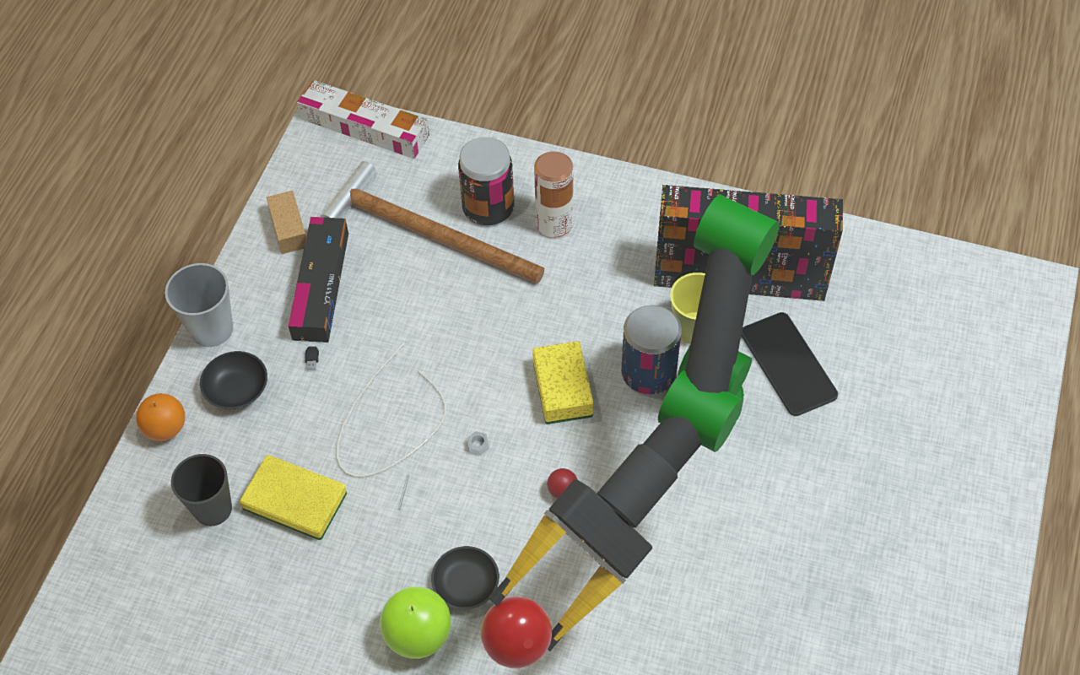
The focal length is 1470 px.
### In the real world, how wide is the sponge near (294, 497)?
0.08 m

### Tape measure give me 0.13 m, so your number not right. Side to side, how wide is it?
0.13 m

